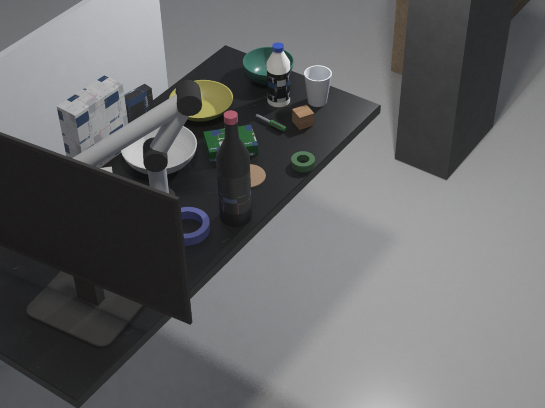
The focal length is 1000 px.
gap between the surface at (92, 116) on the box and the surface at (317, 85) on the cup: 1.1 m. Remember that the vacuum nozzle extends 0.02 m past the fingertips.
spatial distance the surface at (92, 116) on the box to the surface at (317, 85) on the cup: 1.1 m.
